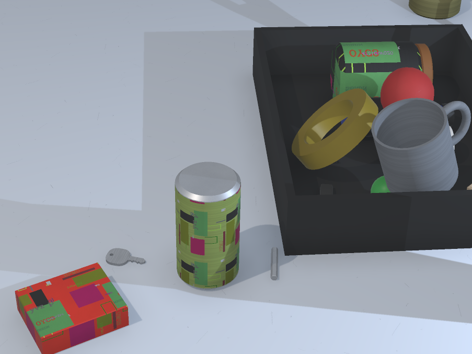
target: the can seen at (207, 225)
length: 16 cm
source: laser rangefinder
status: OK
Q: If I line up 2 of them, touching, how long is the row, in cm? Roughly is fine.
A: It works out to 32 cm.
